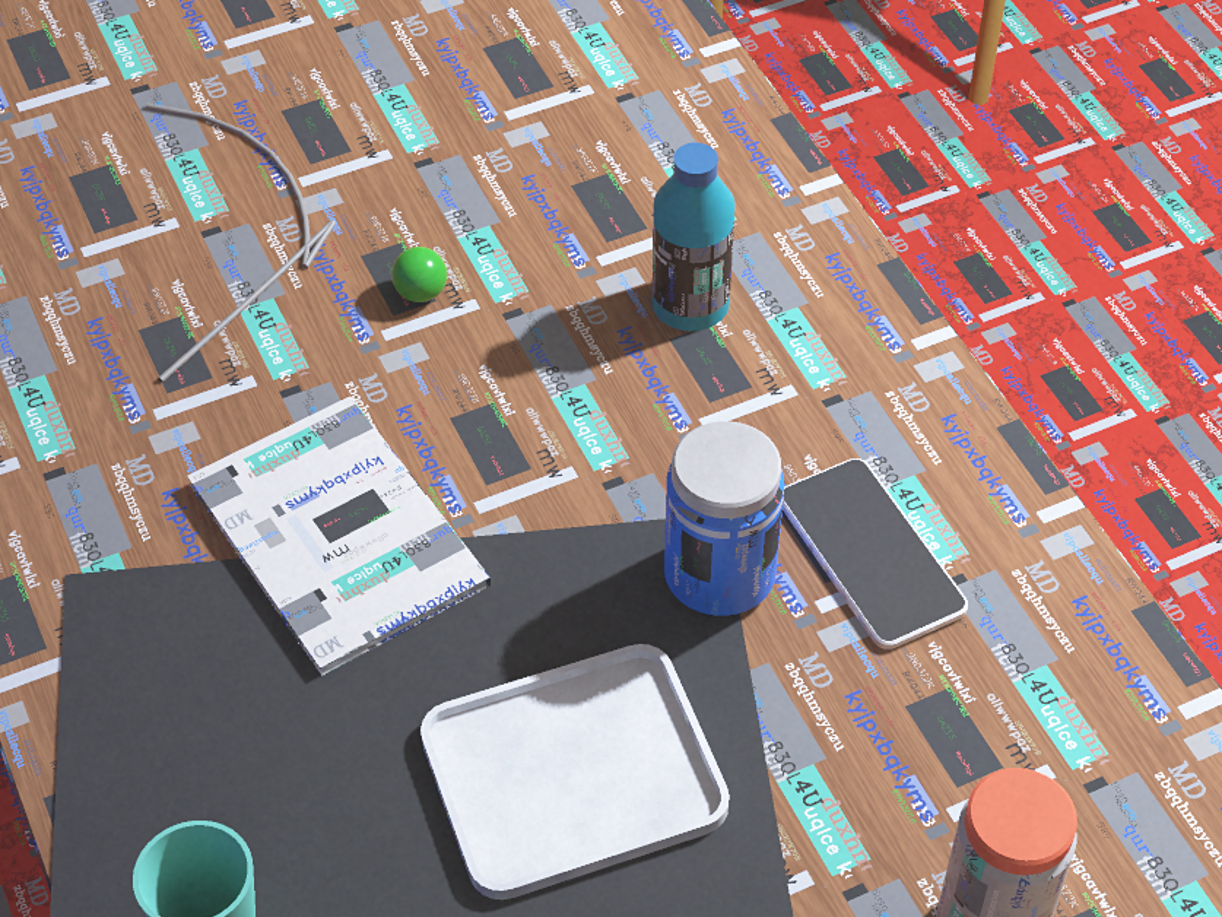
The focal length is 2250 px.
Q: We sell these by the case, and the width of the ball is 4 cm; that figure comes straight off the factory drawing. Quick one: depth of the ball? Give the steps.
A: True size ≈ 4.0 cm (as stated)
Edges: (392, 274), (446, 274)
Size in pixels = 446 - 392 = 54 px
Distance from the camera = focal length * true size / size in pixels = 2250 * 4.0 / 54 = 166.7 cm
